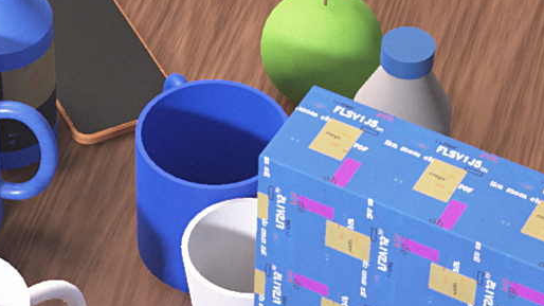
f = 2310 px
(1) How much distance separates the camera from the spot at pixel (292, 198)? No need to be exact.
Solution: The camera is 1.07 m from the spot at pixel (292, 198).
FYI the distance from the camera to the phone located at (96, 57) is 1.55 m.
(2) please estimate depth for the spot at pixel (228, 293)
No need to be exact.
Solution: It's 1.3 m away.
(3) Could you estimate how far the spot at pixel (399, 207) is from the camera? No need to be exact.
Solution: 1.08 m.
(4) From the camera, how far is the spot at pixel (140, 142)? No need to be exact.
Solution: Depth: 1.37 m.
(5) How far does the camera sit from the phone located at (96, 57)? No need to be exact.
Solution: The answer is 1.55 m.
